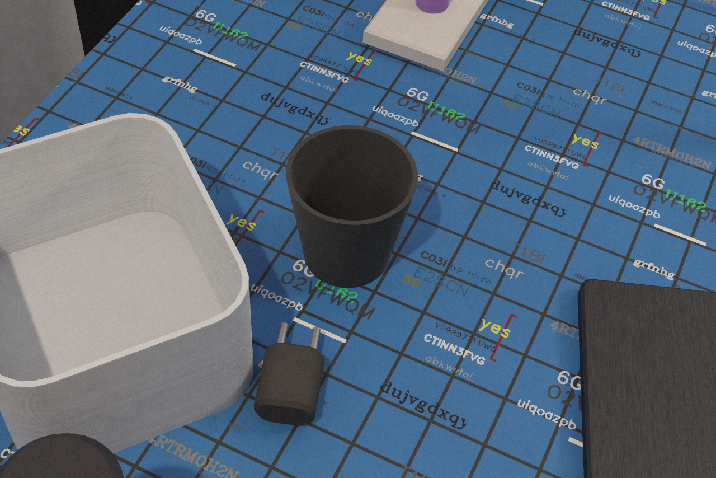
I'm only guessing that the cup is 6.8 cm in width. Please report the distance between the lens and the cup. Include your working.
Real size ≈ 7.0 cm
Edge pixels: (295, 218), (415, 190)
Apparent size = √((415 − 295)² + (218 − 190)²) = 123 px
Focal length ≈ 1080 px
Distance from the camera = focal length × real size ÷ apparent size = 1080 × 7.0 ÷ 123 = 61.5 cm
